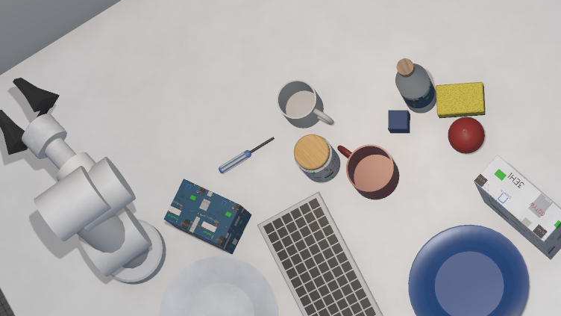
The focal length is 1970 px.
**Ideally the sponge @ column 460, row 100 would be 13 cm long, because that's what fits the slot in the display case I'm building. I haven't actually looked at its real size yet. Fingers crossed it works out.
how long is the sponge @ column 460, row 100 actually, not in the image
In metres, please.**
About 0.09 m.

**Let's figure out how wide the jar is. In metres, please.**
About 0.07 m.

